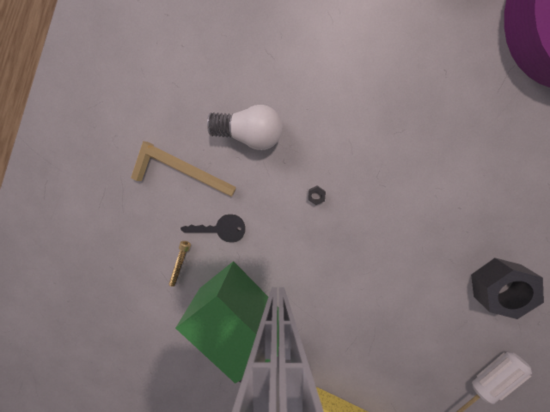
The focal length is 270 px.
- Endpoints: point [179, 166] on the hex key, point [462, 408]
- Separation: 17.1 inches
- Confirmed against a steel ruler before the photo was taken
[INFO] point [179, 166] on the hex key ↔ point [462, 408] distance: 17.1 inches
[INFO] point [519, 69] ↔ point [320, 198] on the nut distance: 8.1 inches
